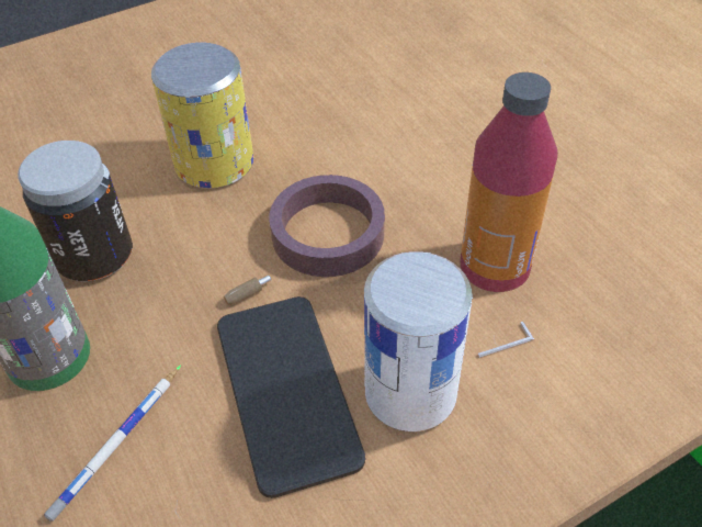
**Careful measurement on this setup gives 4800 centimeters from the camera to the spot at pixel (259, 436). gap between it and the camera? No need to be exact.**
4800 centimeters can't be right. It looks like about 54 centimeters.

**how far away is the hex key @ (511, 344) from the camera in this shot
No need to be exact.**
about 60 centimeters

